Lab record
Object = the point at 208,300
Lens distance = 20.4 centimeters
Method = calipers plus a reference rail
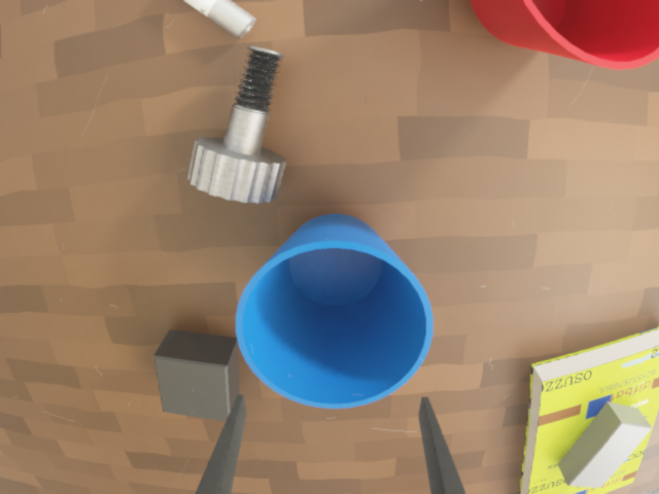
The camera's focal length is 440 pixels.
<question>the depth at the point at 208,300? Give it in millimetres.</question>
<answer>204mm</answer>
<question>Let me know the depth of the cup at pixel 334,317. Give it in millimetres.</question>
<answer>around 193mm</answer>
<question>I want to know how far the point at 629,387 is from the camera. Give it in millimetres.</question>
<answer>around 203mm</answer>
